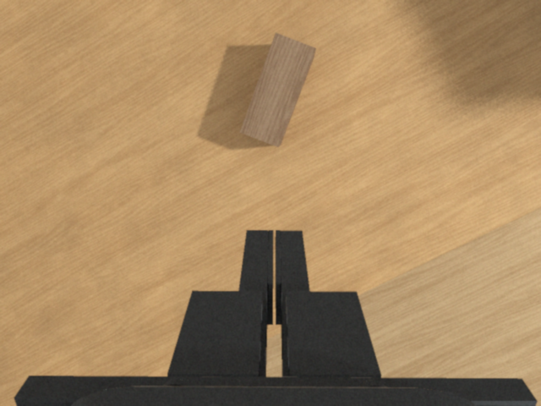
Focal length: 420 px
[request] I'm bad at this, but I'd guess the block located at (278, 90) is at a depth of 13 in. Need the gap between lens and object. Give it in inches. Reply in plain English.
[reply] The block located at (278, 90) sits about 16.4 in away.
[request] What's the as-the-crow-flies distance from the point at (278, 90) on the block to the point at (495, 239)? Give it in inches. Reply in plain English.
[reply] roughly 41.6 in
